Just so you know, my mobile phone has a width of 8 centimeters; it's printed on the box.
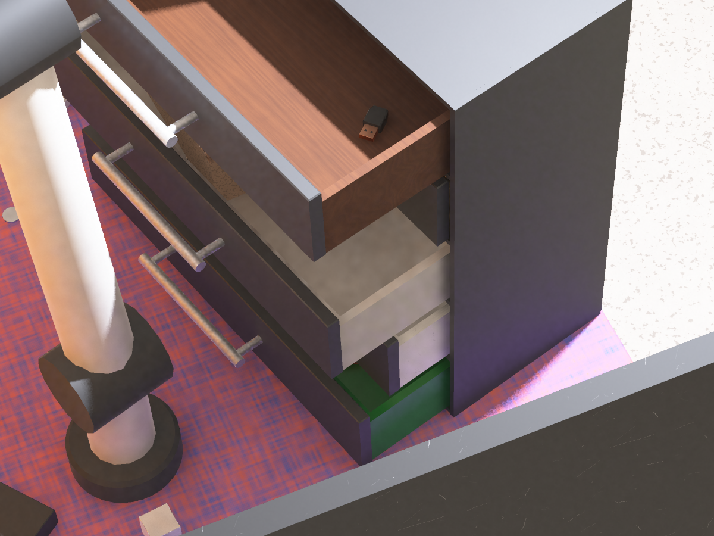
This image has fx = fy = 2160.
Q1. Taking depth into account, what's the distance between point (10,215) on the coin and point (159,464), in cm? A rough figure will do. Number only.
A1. 35

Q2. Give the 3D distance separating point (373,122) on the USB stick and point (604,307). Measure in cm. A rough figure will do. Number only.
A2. 141

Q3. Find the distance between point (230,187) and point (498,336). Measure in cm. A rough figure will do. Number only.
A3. 28

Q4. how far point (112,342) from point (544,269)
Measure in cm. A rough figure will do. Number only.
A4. 39

